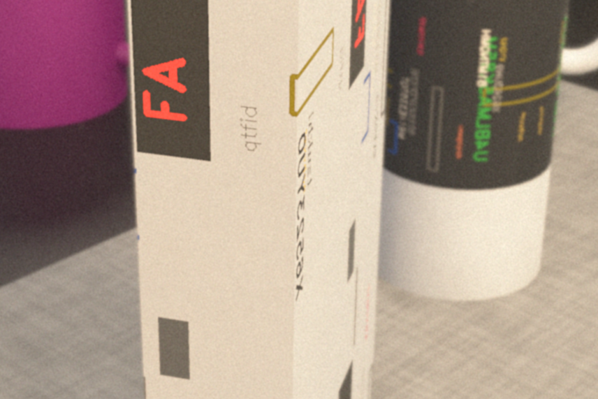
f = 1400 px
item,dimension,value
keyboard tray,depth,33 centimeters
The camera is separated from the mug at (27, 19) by 56 centimeters.
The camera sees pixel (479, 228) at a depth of 44.7 centimeters.
